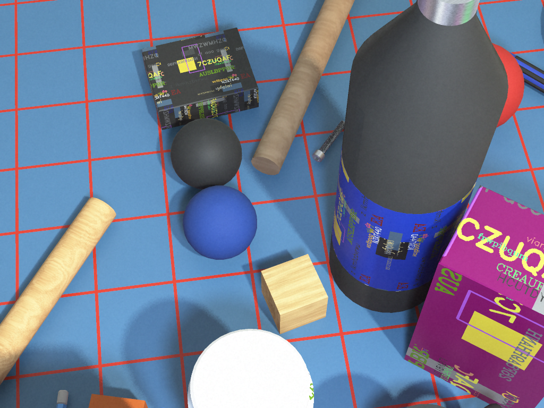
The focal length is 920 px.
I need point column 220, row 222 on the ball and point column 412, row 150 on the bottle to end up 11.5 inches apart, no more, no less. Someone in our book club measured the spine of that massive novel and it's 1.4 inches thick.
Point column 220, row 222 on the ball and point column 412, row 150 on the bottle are 8.3 inches apart.
